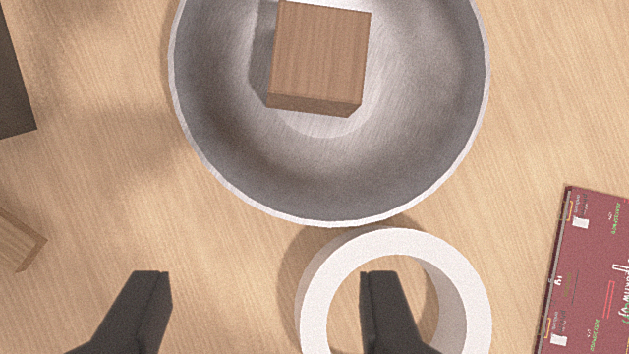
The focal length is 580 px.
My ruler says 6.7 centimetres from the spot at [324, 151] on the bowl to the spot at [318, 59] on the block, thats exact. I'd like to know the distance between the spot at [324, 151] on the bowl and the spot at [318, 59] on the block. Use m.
0.067 m.
